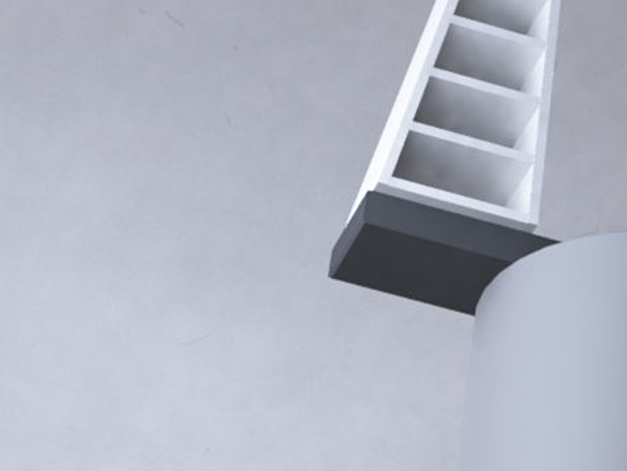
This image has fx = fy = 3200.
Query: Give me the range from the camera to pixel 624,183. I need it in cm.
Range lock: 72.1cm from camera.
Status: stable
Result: 72.1cm
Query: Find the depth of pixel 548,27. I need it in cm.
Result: approx. 51.8cm
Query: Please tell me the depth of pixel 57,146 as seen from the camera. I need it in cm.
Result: approx. 73.6cm
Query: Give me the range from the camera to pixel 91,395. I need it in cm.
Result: approx. 70.1cm
